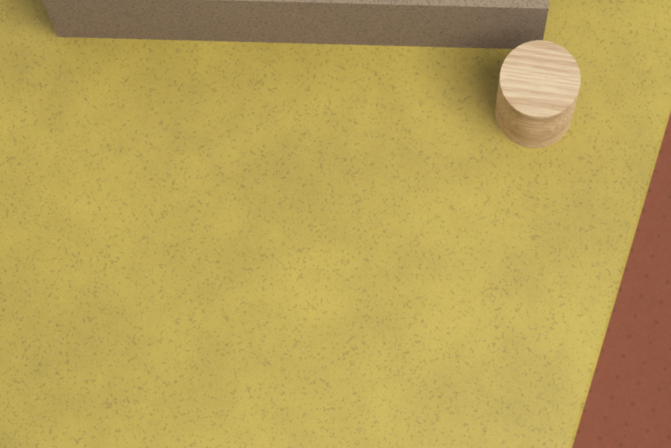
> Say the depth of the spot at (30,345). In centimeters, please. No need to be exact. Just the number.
144
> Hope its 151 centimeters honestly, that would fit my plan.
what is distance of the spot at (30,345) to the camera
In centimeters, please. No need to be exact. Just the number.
144
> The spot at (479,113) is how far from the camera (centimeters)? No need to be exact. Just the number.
147
